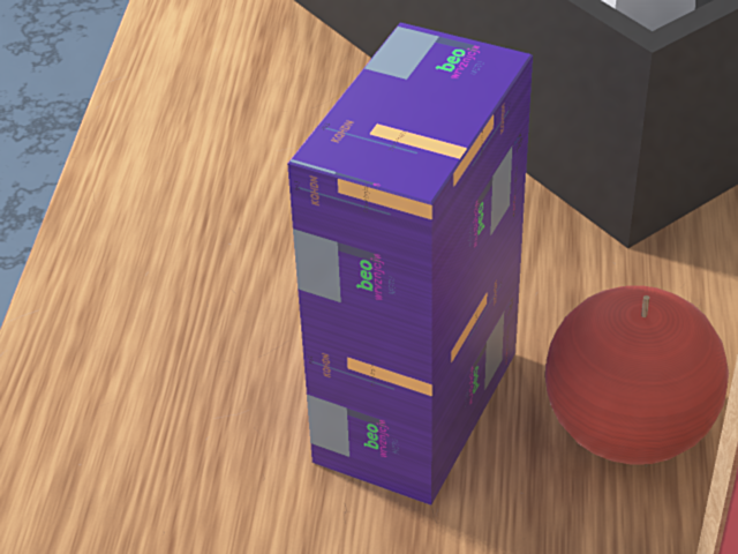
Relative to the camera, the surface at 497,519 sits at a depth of 0.64m.
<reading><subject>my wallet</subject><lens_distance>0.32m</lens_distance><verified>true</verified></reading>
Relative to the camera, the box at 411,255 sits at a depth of 0.55m.
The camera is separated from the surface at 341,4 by 0.889m.
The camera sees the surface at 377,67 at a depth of 0.588m.
